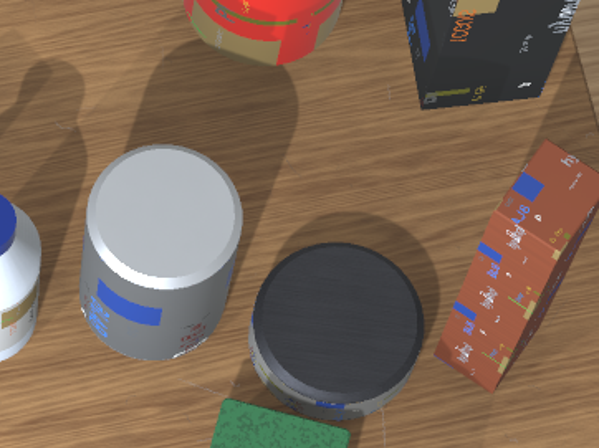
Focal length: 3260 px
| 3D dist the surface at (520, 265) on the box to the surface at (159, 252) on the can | 17 cm |
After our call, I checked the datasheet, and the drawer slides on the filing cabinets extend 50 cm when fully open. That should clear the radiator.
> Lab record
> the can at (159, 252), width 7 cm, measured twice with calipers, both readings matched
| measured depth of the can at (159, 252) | 151 cm |
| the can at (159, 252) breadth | 7 cm |
